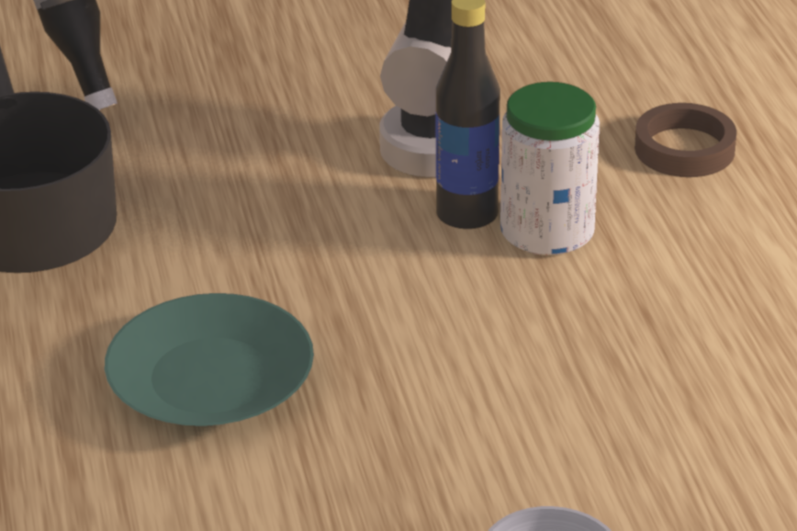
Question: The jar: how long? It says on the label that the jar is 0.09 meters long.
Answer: 0.09 meters

